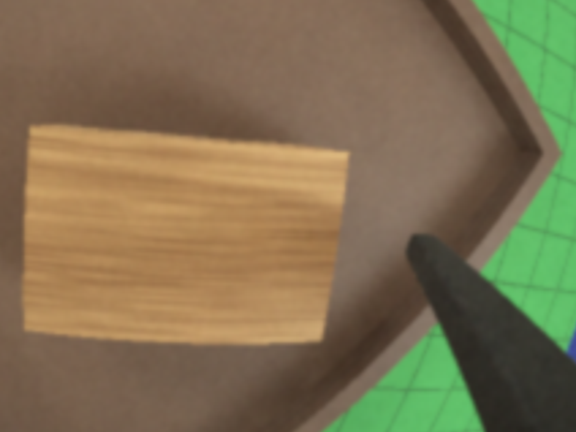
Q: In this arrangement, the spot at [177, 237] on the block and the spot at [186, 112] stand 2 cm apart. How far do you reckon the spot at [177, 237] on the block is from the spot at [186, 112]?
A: 2 cm
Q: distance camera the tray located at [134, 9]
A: 5.5 cm
